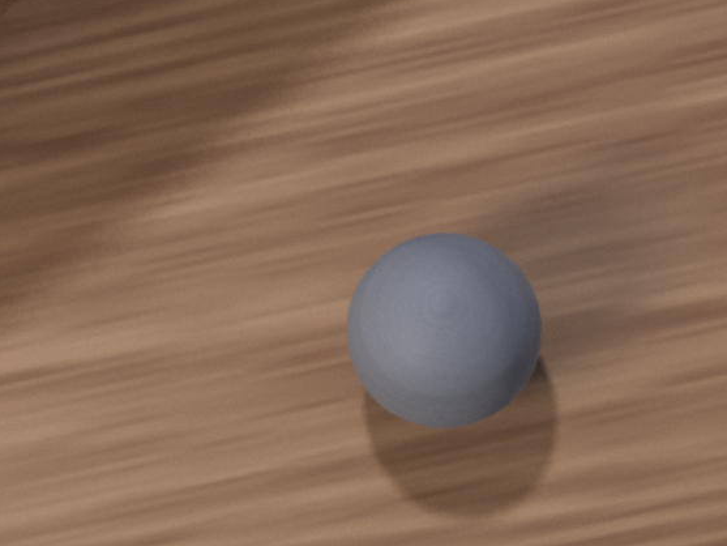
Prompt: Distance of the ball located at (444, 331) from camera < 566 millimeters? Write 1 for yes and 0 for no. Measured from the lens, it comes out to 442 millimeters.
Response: 1

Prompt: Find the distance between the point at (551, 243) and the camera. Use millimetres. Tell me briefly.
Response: 474 millimeters from the camera.

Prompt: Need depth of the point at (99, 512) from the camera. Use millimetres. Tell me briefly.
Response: The depth is 465 millimeters.

